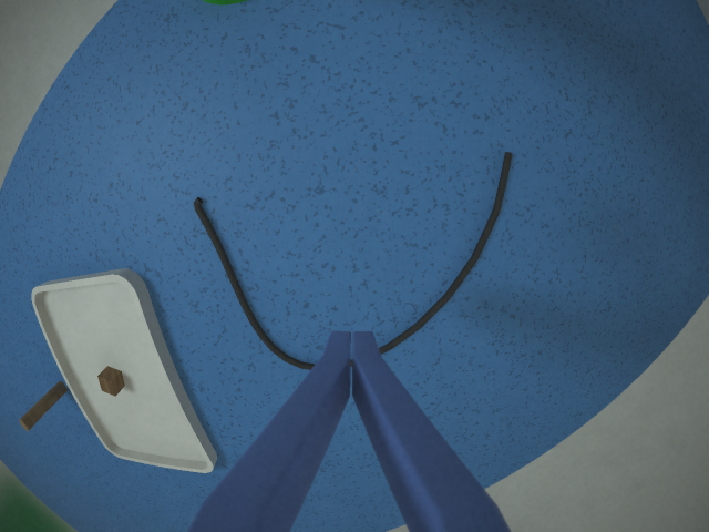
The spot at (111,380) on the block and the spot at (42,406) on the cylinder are 14.2cm apart.
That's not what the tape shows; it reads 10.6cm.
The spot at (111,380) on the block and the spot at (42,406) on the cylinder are 10.6cm apart.
